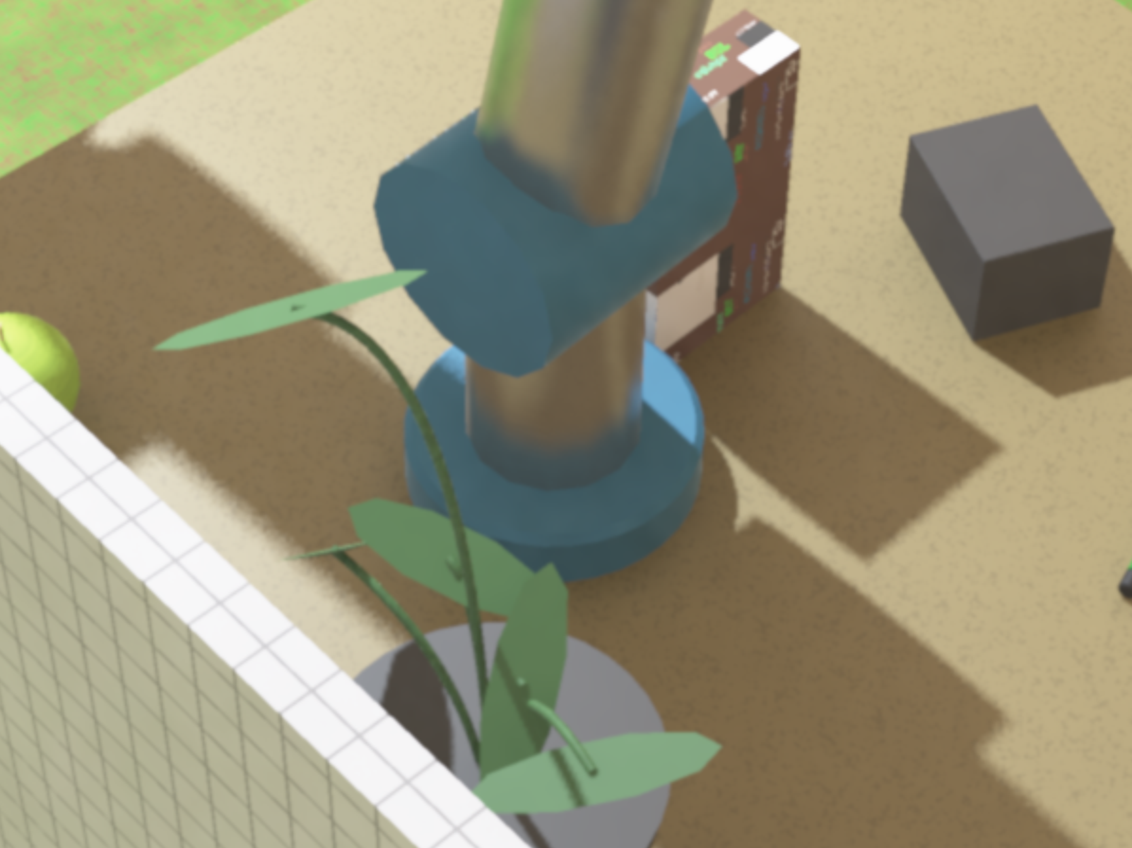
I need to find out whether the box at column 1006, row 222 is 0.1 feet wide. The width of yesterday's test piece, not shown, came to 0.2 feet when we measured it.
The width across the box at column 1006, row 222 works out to 0.3 feet.
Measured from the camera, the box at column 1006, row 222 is 5.2 feet away.
